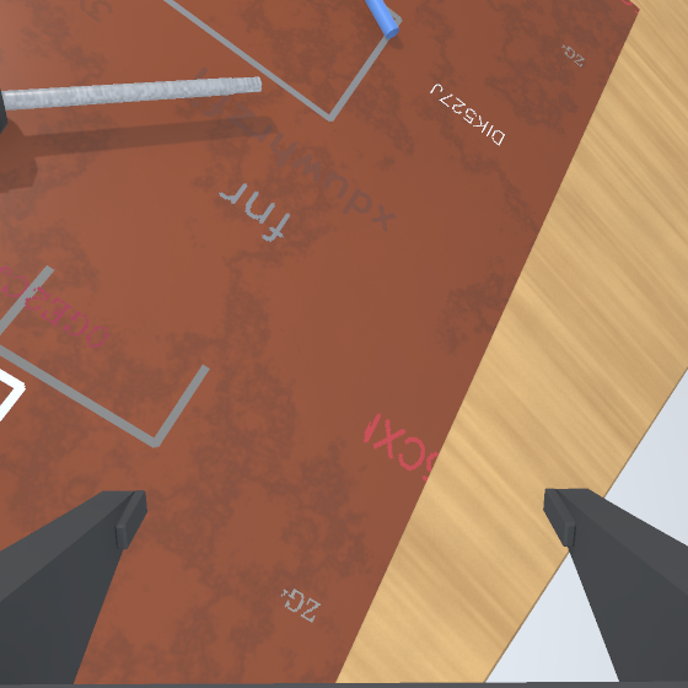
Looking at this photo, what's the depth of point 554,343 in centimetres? 26.3
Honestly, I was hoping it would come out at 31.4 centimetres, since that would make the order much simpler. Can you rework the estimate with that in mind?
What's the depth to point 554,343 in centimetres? 26.3
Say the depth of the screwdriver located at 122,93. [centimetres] 21.1
